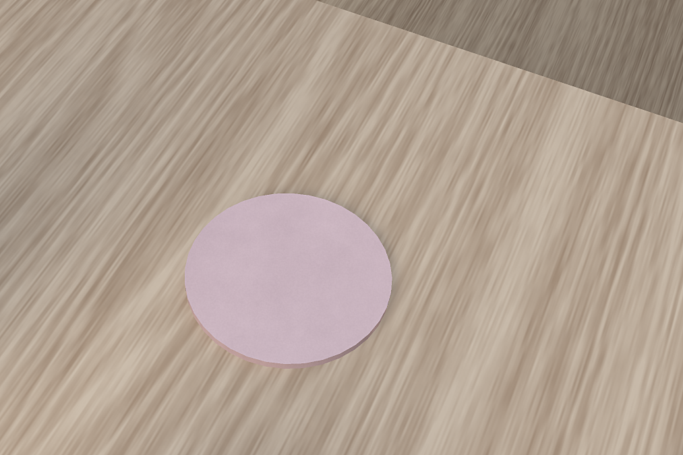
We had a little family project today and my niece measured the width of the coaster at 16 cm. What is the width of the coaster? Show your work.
Physical span ≈ 16.0 cm (your figure)
There's nothing to calculate: the width is 16.0 cm.
